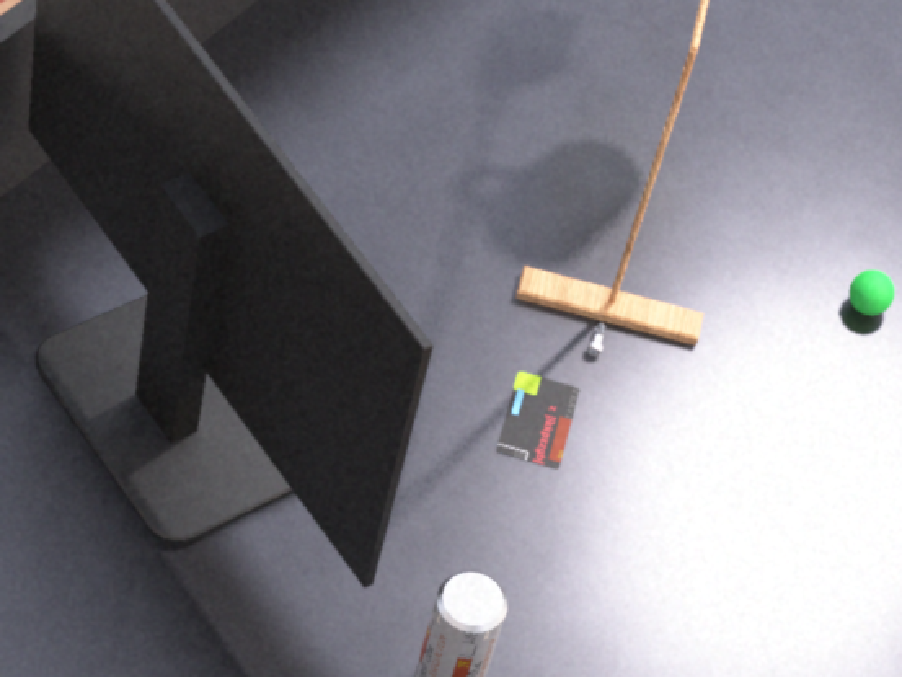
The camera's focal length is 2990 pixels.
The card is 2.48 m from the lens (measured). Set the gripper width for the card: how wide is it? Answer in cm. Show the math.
Distance ≈ 248.0 cm (given)
Endpoints: (508, 411), (568, 428)
Span in the image = √((568 − 508)² + (428 − 411)²) = 62 px
Physical span = distance × span in the image ÷ focal length = 248.0 × 62 ÷ 2990 = 5.1 cm
